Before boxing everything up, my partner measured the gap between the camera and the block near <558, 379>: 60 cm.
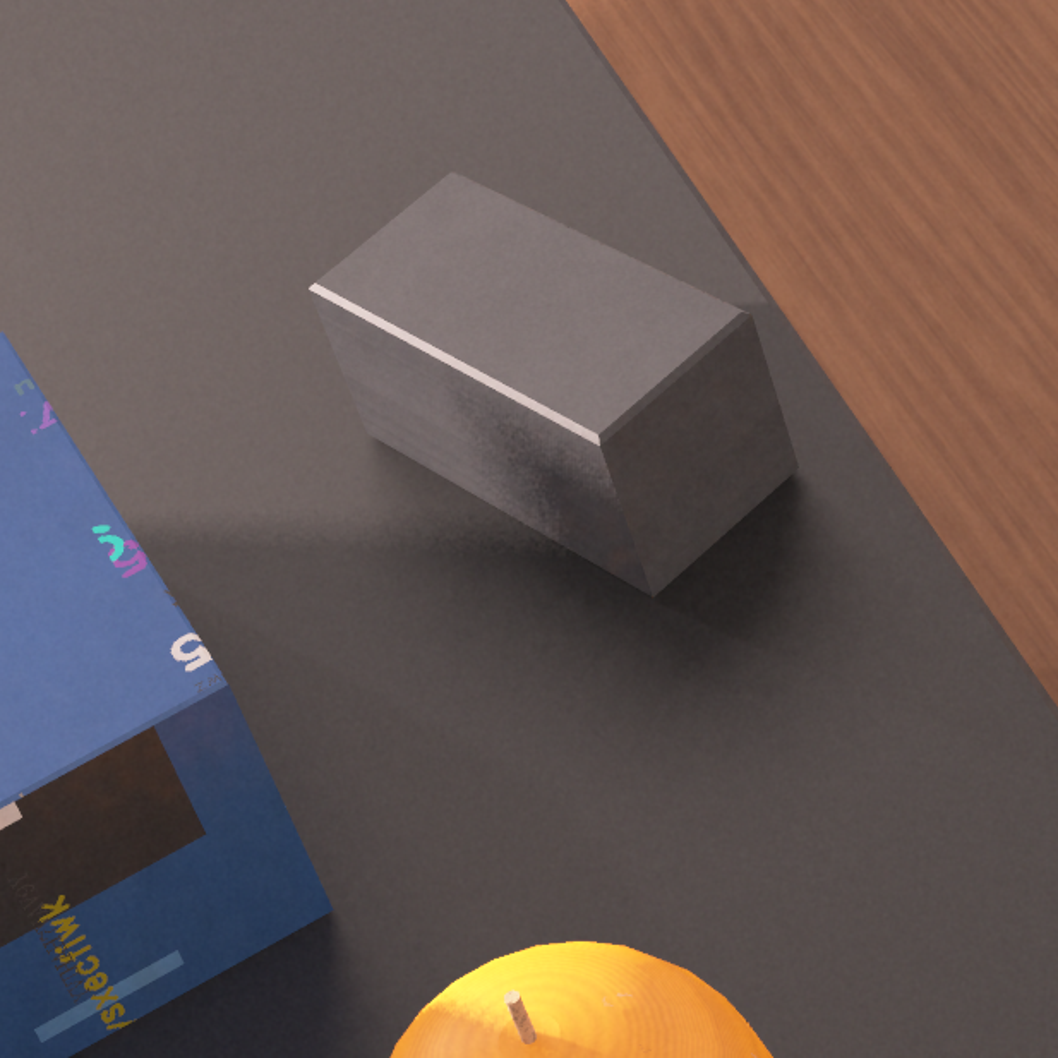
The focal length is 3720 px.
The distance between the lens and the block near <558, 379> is 60 cm.
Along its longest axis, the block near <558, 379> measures 8.2 cm.
